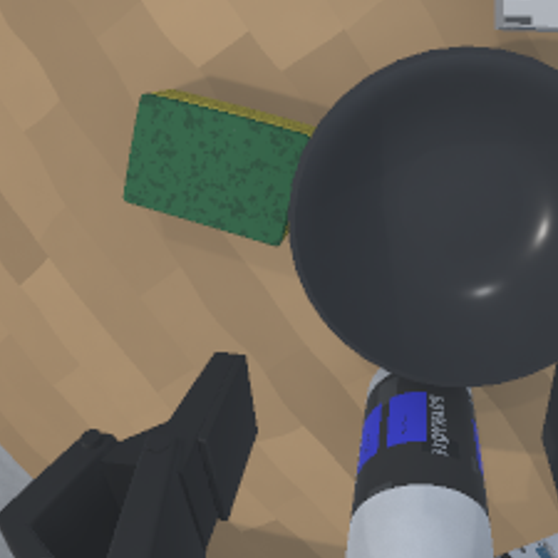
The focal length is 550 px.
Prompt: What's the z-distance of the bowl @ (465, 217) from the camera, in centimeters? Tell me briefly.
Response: That's 26.6 centimeters.

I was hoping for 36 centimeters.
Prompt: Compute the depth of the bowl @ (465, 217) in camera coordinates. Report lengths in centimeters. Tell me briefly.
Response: The bowl @ (465, 217) sits about 26.6 centimeters away.

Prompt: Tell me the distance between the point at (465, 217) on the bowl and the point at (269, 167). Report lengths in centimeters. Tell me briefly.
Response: About 10.2 centimeters.

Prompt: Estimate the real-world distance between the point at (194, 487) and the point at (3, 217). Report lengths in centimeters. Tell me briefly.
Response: I get 30 centimeters.

